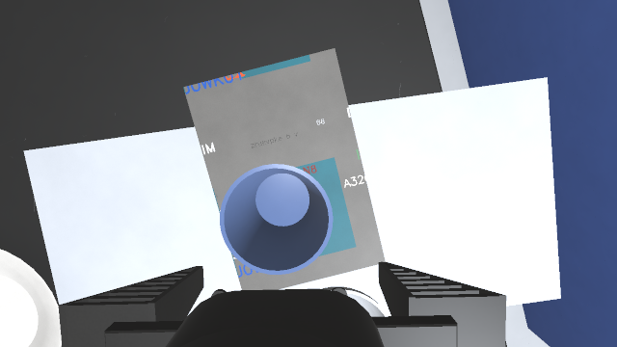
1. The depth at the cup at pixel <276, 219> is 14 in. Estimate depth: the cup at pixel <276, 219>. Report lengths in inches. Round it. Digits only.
14
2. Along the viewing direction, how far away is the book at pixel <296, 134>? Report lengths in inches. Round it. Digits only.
14
